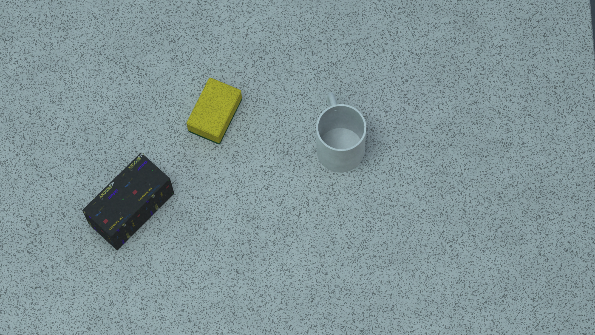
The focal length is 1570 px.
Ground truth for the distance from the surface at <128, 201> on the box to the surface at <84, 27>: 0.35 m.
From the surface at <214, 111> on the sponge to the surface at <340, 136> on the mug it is 0.21 m.
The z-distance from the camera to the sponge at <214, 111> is 2.51 m.
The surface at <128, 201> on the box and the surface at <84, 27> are 0.35 m apart.
